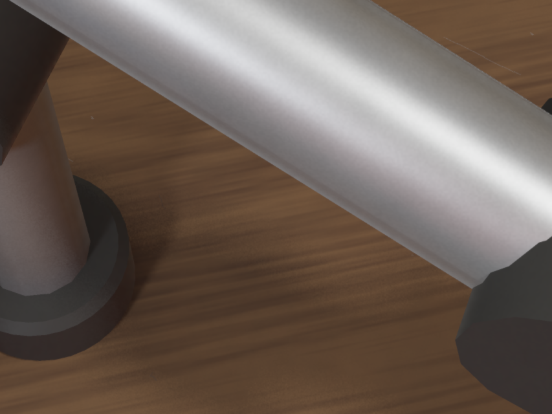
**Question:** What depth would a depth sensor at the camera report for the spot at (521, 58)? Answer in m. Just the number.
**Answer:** 0.636

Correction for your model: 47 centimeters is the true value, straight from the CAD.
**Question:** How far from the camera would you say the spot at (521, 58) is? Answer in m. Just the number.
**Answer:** 0.47

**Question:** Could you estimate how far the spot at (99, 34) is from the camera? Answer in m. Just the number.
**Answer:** 0.222

